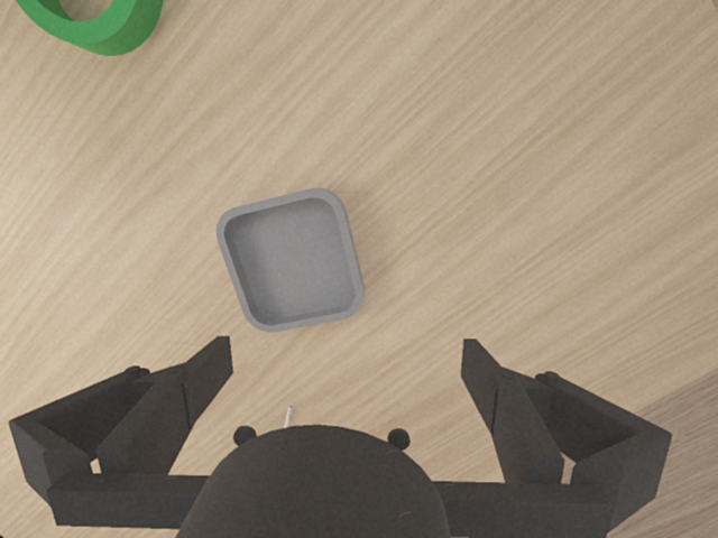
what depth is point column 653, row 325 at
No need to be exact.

28 centimetres

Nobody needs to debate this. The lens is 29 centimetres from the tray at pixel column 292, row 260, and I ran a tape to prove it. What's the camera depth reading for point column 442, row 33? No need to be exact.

24 centimetres

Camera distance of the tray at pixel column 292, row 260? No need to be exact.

29 centimetres

